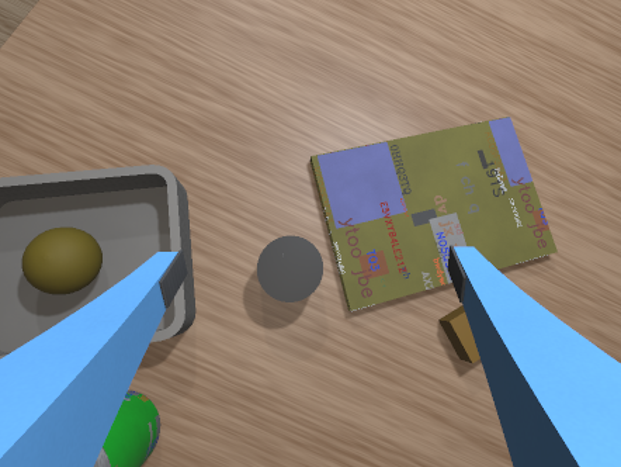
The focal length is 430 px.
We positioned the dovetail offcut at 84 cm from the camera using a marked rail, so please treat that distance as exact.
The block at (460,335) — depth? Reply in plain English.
40 cm.
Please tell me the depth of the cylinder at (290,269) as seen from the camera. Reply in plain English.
Somewhere near 38.1 cm.
